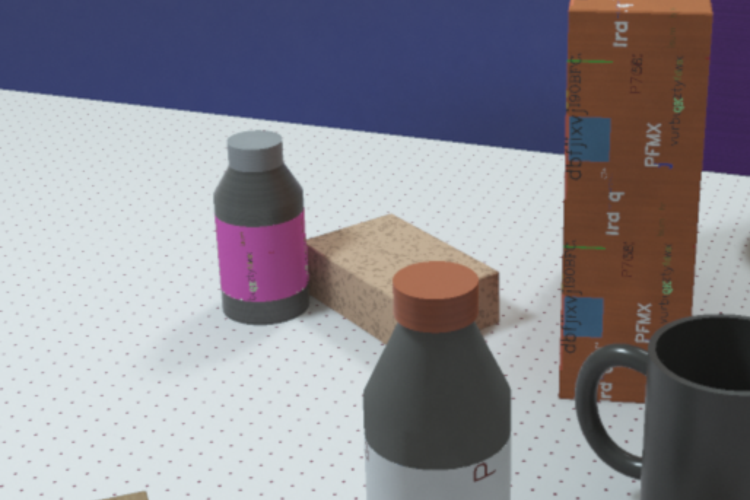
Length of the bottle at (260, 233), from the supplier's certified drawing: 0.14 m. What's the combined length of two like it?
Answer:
0.28 m
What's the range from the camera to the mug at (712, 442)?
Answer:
0.716 m
